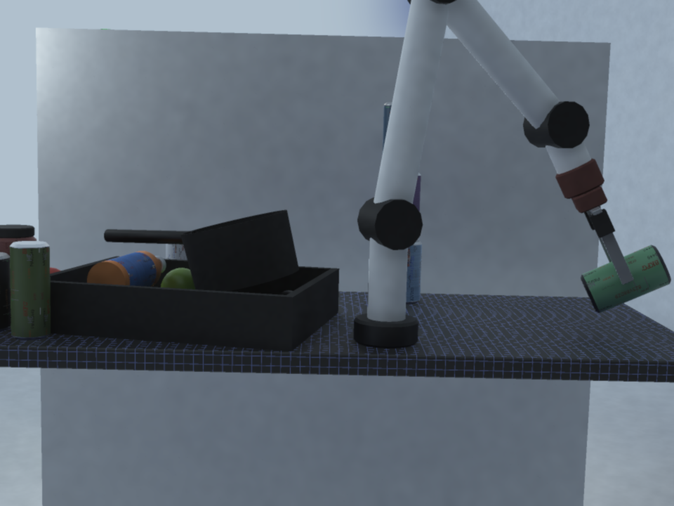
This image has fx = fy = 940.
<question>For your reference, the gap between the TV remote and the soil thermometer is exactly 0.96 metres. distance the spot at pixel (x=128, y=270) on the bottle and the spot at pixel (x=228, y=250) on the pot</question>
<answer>It comes to 0.15 metres.</answer>
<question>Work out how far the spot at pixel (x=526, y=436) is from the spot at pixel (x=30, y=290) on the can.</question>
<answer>1.14 metres or so.</answer>
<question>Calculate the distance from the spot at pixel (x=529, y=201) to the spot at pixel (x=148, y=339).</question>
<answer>Approximately 0.93 metres.</answer>
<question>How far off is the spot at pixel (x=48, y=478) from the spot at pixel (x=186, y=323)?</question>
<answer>They're about 0.89 metres apart.</answer>
